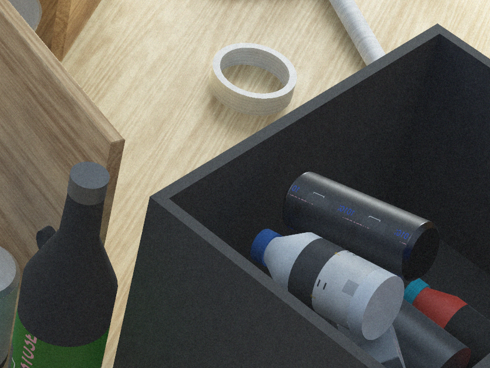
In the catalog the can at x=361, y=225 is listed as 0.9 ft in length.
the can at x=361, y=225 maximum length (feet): 0.9
